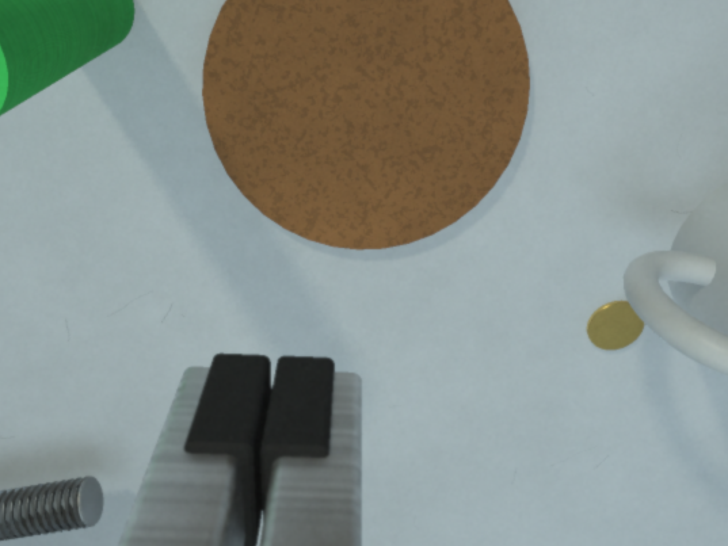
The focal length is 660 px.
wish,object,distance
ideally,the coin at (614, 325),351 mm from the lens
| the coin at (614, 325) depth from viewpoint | 252 mm. |
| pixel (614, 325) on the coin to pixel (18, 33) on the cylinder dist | 216 mm. |
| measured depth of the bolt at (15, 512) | 254 mm. |
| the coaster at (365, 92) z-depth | 204 mm. |
